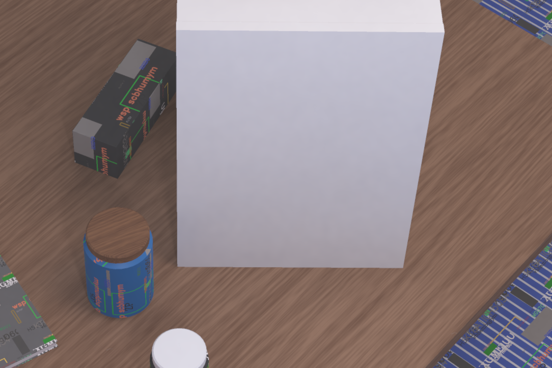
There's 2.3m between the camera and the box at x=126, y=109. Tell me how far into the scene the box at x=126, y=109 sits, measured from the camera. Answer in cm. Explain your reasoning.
Distance = 230.0 cm (from the question)
No estimate is needed, so the answer is 230.0 cm.
